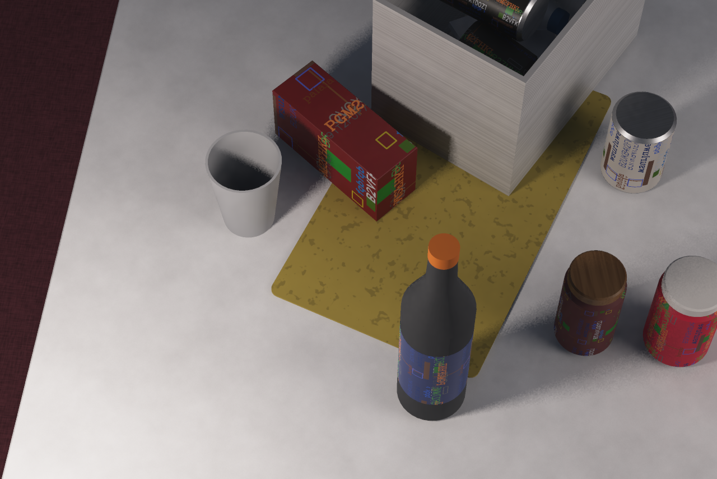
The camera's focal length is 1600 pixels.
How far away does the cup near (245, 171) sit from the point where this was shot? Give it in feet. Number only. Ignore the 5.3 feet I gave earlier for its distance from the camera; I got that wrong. 6.1
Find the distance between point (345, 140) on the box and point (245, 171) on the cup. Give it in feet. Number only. 0.4
